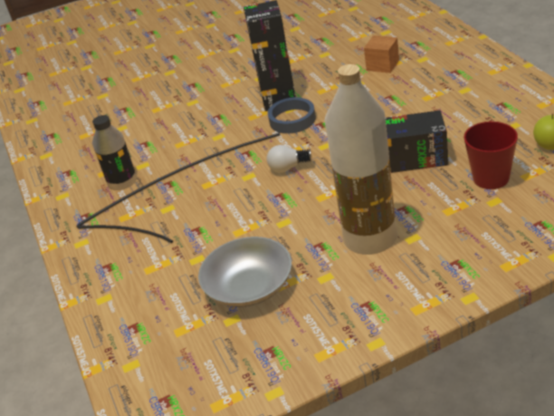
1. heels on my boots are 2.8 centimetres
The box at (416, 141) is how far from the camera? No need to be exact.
approximately 141 centimetres
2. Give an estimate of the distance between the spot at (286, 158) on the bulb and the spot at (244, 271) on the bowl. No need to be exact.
approximately 26 centimetres
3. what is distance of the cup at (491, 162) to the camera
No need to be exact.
approximately 132 centimetres
